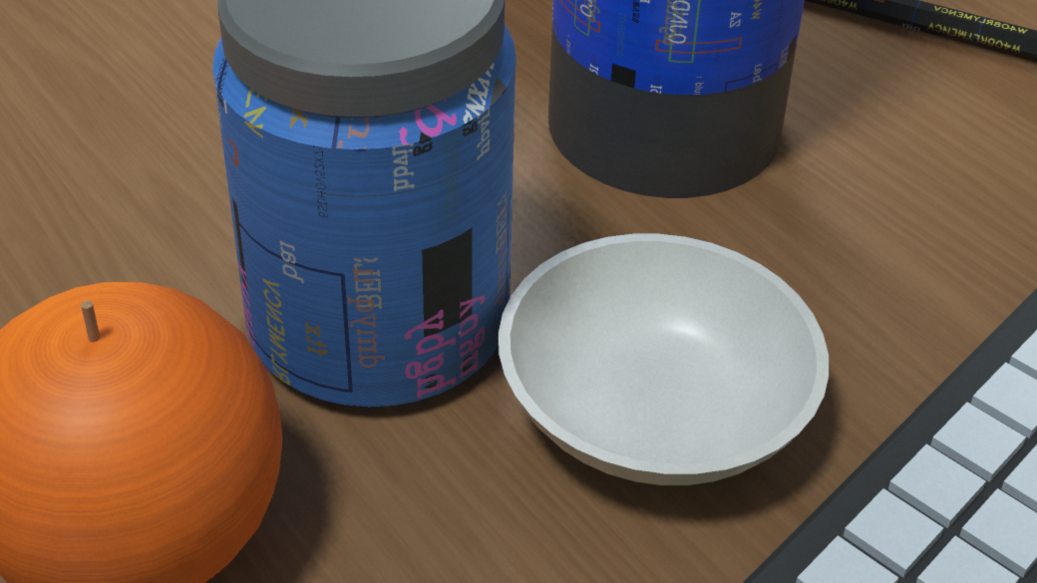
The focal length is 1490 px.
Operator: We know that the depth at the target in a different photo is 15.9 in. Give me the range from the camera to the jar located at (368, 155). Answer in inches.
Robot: 13.3 in
